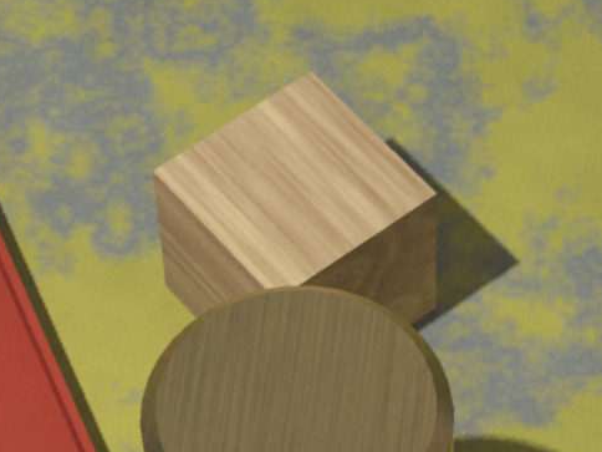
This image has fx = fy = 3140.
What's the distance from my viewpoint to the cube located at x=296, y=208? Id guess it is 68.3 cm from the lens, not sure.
The cube located at x=296, y=208 is at a depth of 83.8 cm.
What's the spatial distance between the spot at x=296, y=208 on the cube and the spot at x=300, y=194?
Measured point to point, the spot at x=296, y=208 on the cube and the spot at x=300, y=194 are 0.5 cm apart.
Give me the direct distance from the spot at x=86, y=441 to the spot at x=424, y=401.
Straight-line distance, the spot at x=86, y=441 to the spot at x=424, y=401: 13.9 cm.
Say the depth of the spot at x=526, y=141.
The distance from the camera to the spot at x=526, y=141 is 91.8 cm.
